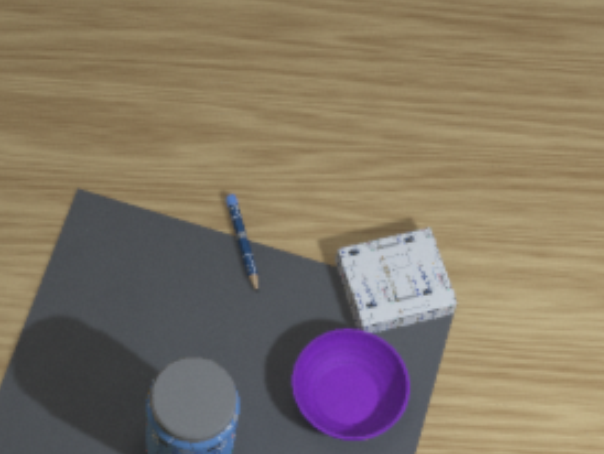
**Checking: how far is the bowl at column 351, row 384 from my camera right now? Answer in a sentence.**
The bowl at column 351, row 384 is at a depth of 1.58 m.

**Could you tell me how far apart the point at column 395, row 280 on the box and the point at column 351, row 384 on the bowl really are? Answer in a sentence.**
Taking depth into account, the point at column 395, row 280 on the box and the point at column 351, row 384 on the bowl are 0.11 m apart.

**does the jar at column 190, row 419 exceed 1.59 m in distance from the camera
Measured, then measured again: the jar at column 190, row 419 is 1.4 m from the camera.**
nope

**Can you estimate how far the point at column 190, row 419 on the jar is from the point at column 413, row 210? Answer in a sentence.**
The vector from the point at column 190, row 419 on the jar to the point at column 413, row 210 has a length of 0.36 m.

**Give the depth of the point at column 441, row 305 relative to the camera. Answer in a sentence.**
The camera sees the point at column 441, row 305 at a depth of 1.58 m.

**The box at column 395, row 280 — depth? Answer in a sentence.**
In camera coordinates, the box at column 395, row 280 has a depth of 1.58 m.

